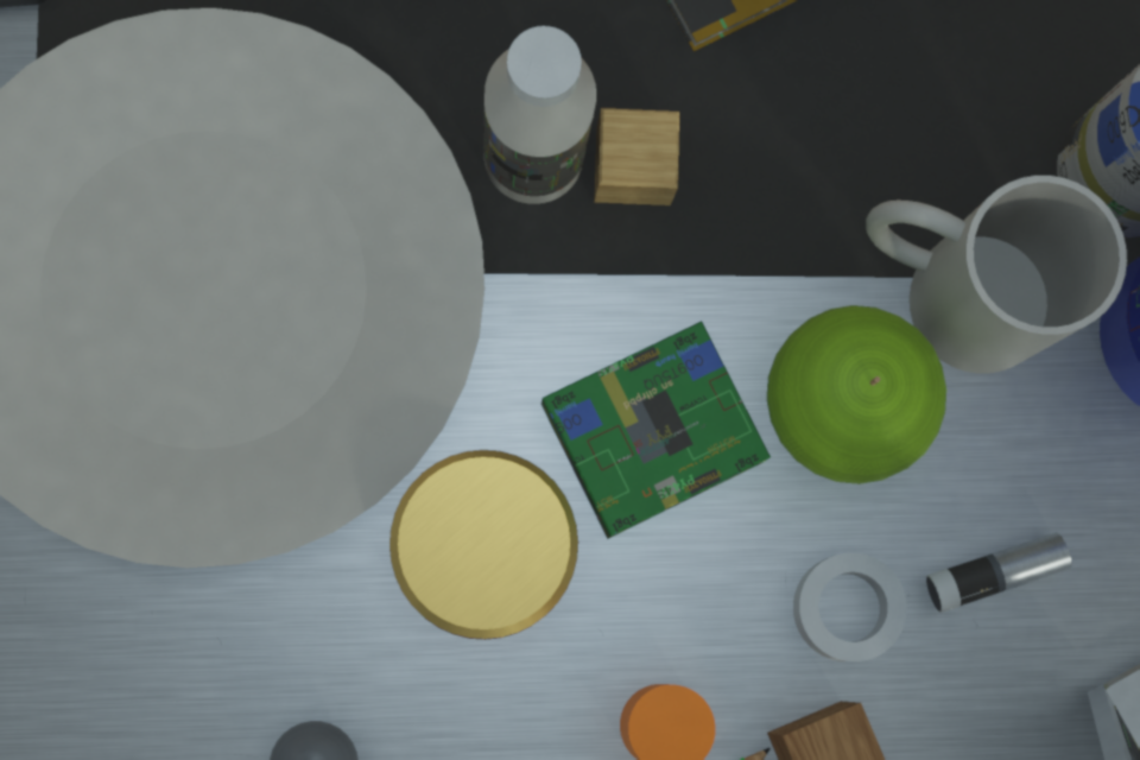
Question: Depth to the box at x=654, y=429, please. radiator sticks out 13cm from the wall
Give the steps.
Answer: Physical span ≈ 8.4 cm
Opposite edges: (573, 469), (735, 388)
Span in the image = √((735 - 573)² + (469 - 388)²) = 181 px
Focal length ≈ 1970 px
Depth = focal length × physical span / span in the image = 1970 × 8.4 / 181 = 91.4 cm
